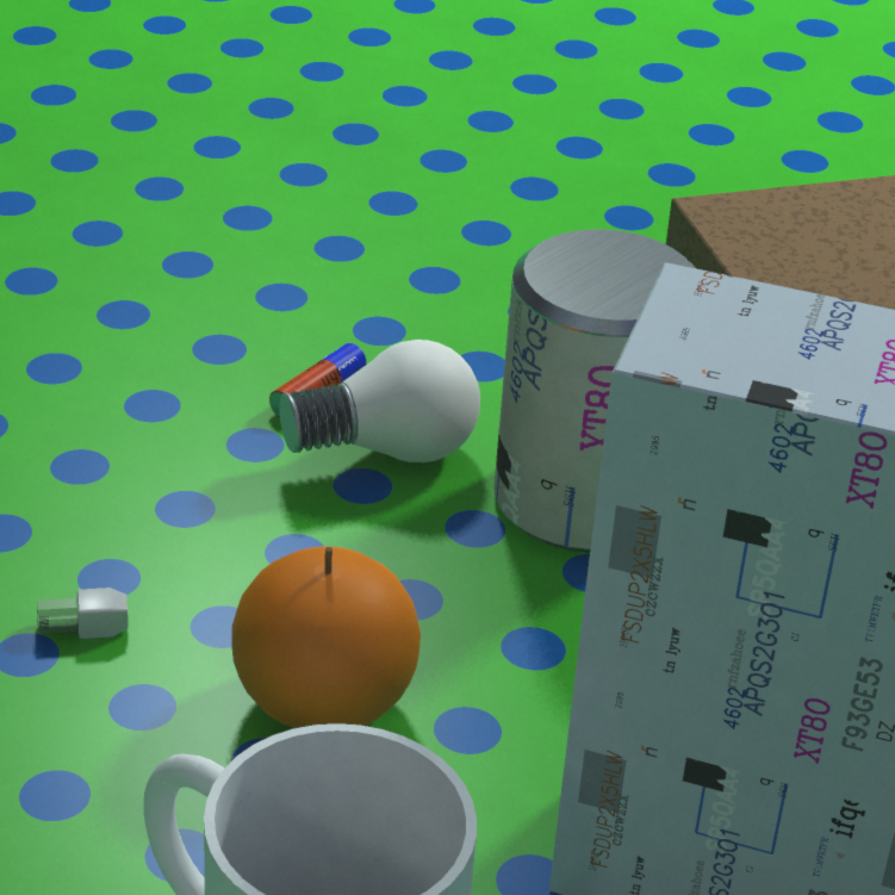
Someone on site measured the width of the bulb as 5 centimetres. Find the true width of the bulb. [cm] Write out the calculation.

Physical size = 5.0 cm (as stated)
No estimate is needed, so the answer is 5.0 cm.
